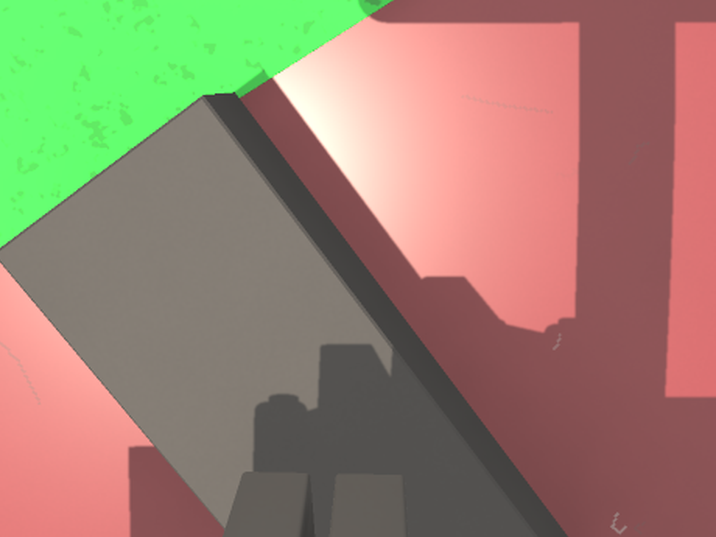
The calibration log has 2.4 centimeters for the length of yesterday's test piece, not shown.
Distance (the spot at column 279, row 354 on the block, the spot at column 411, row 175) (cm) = 4.9
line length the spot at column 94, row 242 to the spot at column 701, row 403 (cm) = 12.8
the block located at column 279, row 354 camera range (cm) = 13.5
